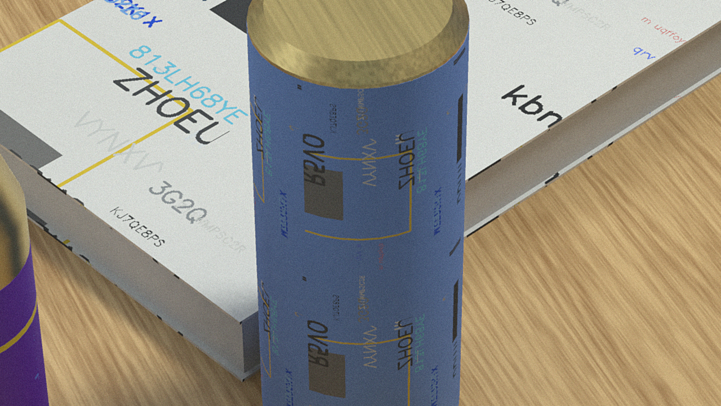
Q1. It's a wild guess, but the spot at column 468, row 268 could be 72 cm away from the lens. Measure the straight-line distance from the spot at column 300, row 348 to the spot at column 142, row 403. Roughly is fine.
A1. 7 cm

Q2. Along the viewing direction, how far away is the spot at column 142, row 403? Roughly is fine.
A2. 71 cm

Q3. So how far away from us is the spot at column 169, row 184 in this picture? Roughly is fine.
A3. 75 cm

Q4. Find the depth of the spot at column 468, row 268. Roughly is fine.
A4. 75 cm

